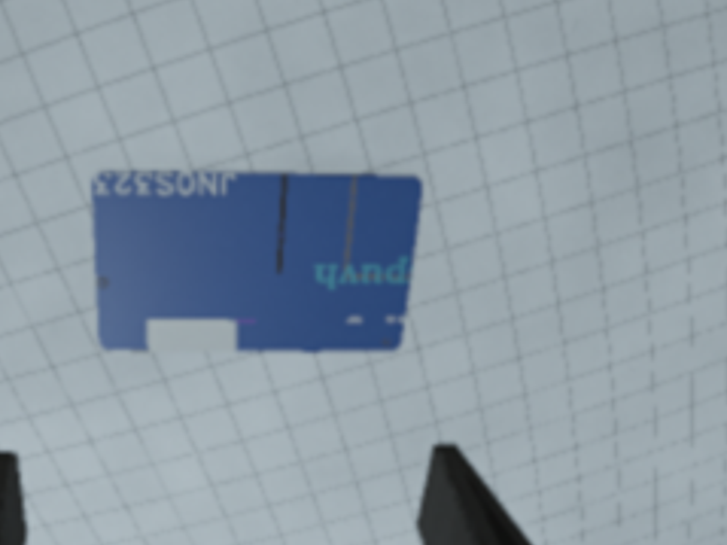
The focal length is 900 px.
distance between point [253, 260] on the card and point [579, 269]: 9 cm.
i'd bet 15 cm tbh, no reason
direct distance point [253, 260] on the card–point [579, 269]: 9 cm.
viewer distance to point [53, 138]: 21 cm.
